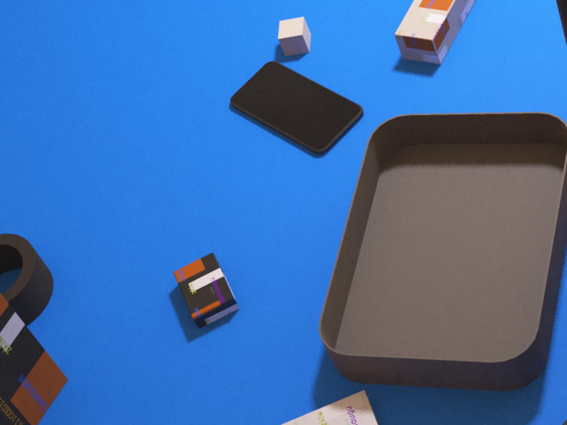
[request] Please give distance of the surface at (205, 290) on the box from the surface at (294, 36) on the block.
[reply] 36cm
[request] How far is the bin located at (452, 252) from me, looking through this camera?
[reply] 152cm
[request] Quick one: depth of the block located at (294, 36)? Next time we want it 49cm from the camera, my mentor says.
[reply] 175cm
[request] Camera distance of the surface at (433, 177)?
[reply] 159cm
